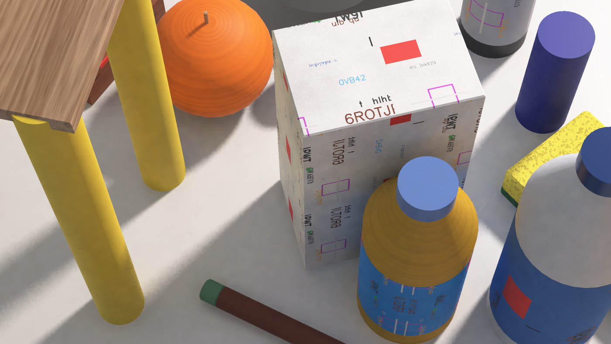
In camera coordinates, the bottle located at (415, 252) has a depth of 58.9 centimetres.
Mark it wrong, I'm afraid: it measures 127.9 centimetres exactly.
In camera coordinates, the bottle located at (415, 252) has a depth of 127.9 centimetres.
